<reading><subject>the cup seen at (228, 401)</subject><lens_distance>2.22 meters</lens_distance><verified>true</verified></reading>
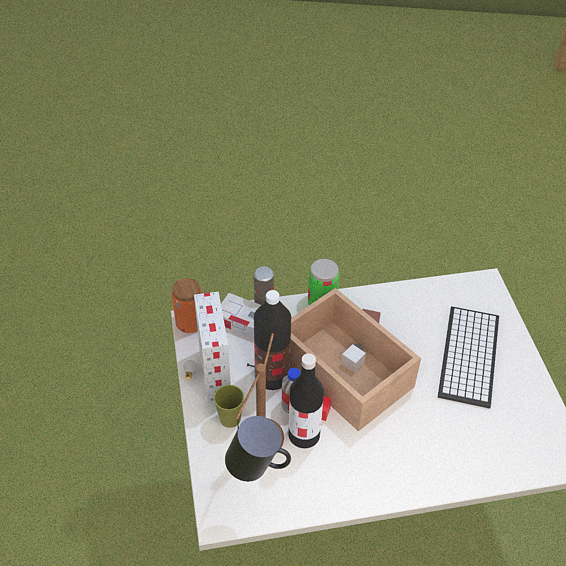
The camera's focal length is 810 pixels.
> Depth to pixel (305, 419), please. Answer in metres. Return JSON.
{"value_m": 2.07}
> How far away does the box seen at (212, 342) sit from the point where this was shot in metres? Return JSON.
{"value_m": 2.09}
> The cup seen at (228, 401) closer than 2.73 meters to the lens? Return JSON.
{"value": true}
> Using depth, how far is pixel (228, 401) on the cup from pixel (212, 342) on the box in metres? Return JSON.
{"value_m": 0.22}
